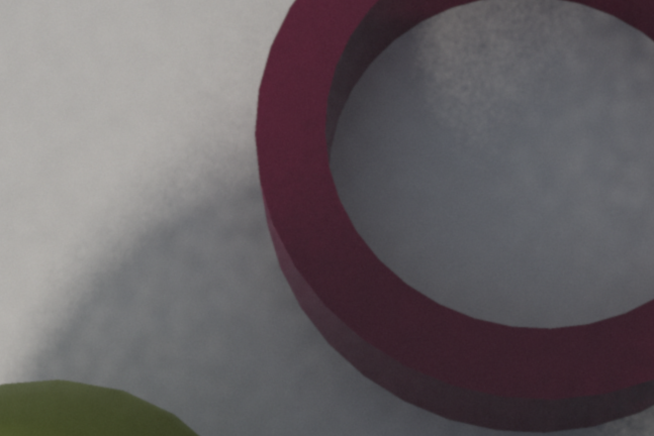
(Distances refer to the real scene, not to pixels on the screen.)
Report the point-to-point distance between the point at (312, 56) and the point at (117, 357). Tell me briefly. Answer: Somewhere around 66 mm.
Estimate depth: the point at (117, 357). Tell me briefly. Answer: I'd estimate 352 mm.
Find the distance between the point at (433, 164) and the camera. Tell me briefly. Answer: I'd say 363 mm.
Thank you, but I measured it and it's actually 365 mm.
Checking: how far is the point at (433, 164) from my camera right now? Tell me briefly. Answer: 365 mm.
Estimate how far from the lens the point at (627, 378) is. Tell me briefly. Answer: 324 mm.
